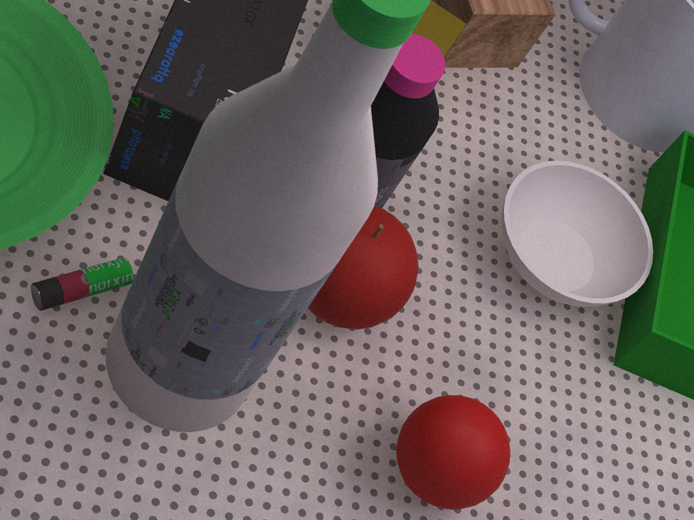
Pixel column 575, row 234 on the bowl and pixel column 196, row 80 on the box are 25.8 cm apart.
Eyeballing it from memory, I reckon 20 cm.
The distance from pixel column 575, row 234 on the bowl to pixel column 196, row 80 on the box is 25.8 cm.
